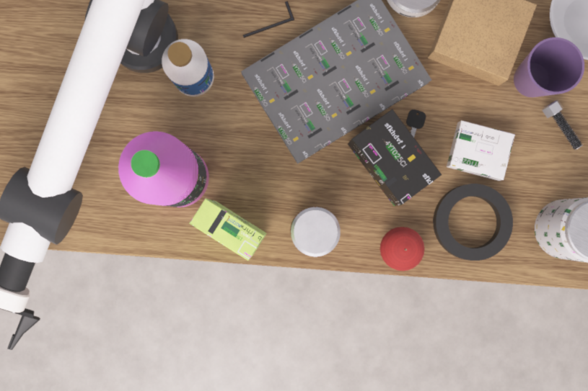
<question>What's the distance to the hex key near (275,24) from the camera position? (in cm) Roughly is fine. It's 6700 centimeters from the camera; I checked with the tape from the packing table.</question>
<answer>Roughly 124 centimeters. The 6700 centimeters figure must have the wrong number or unit.</answer>
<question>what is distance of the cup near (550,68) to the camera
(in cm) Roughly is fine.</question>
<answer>123 centimeters</answer>
